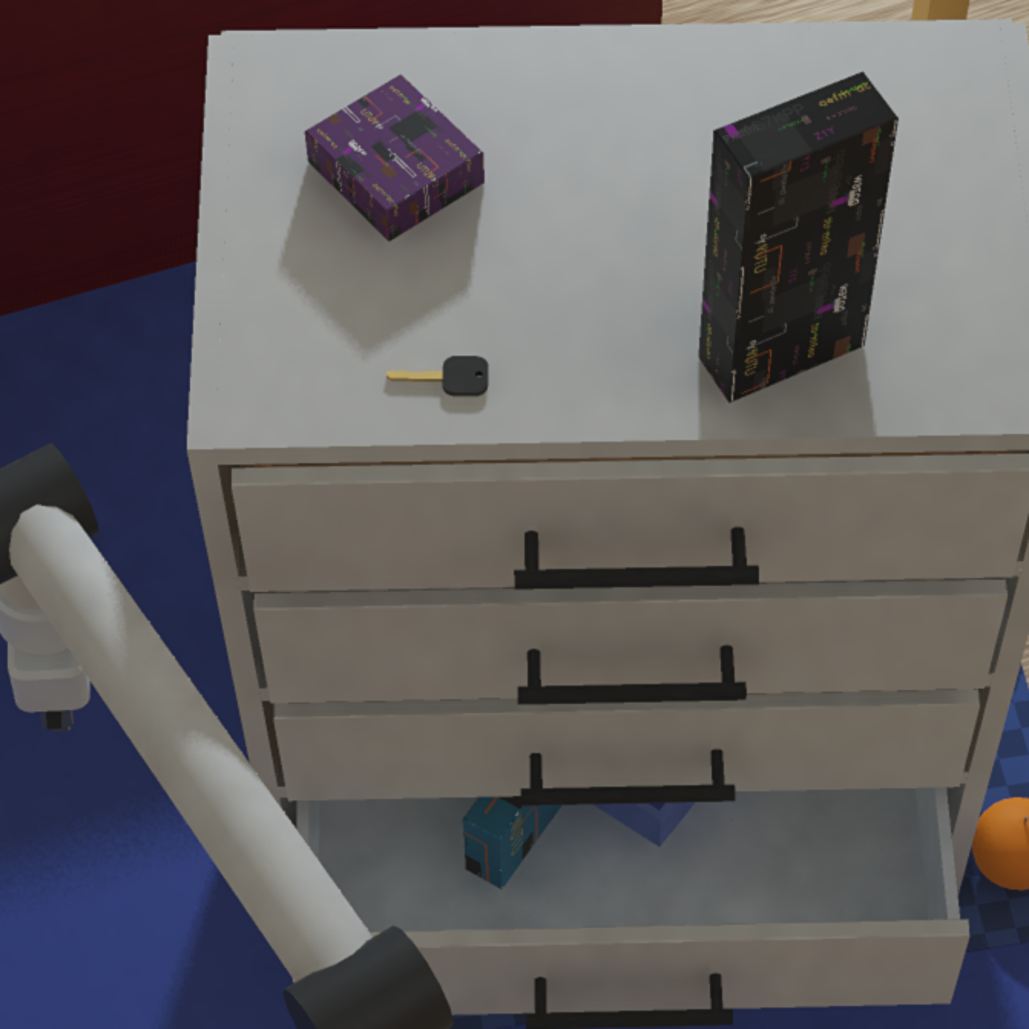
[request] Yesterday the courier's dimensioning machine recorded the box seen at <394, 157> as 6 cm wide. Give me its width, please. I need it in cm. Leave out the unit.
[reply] 6
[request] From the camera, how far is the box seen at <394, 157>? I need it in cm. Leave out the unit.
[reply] 115
